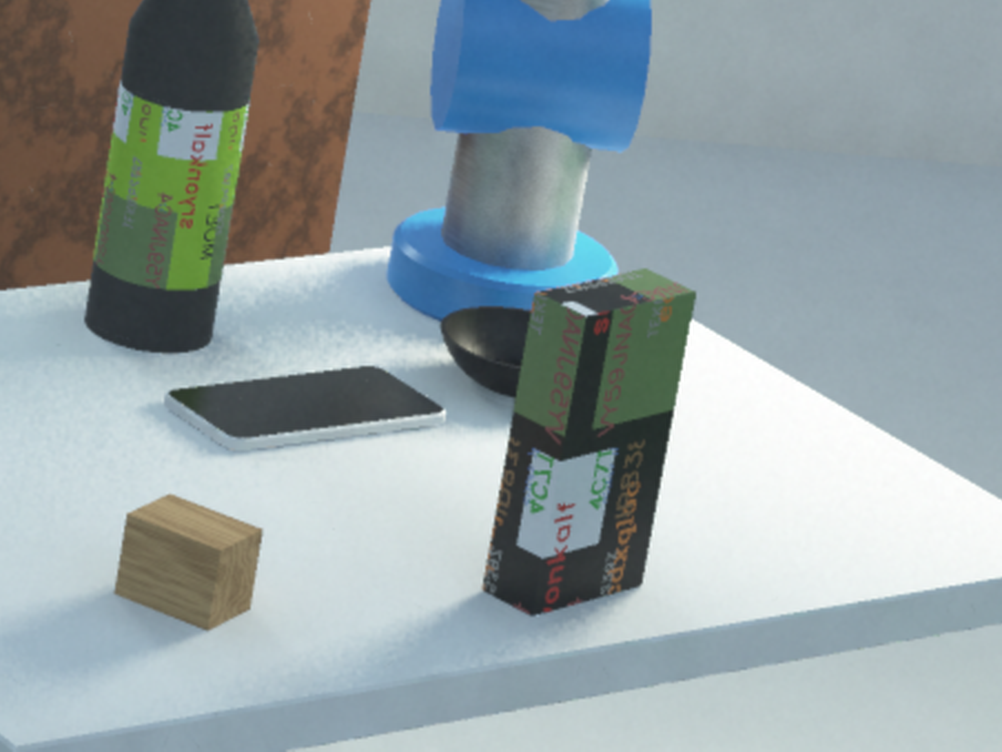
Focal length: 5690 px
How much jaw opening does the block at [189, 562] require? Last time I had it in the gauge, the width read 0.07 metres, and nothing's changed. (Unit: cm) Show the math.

Actual size ~ 7.0 cm (given)
No estimate is needed, so the answer is 7.0 cm.
